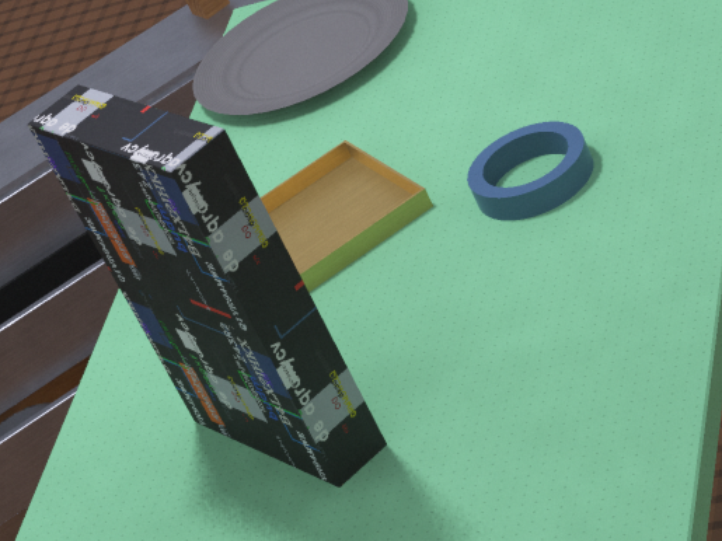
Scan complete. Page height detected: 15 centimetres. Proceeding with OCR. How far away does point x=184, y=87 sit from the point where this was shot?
334 centimetres.

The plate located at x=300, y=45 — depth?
258 centimetres.

